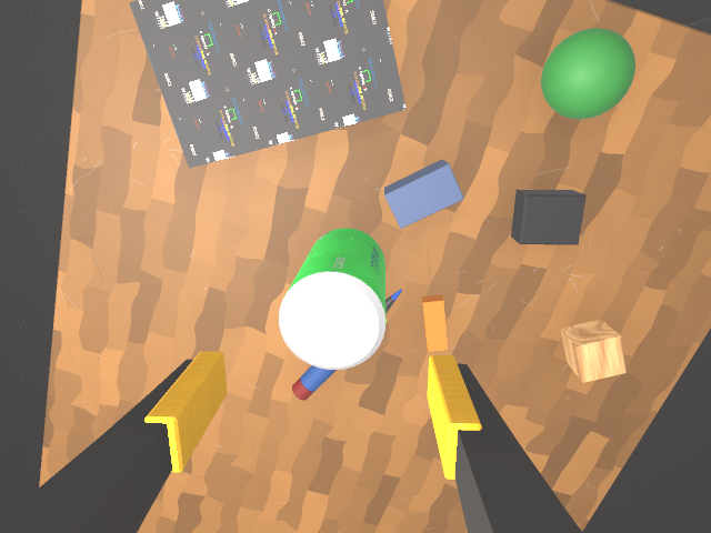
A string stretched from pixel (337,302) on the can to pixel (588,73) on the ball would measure 21.2 cm.
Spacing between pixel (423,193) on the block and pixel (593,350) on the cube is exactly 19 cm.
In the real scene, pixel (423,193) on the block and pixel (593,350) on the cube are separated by 19 cm, point to point.
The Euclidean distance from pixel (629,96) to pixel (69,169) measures 44.9 cm.
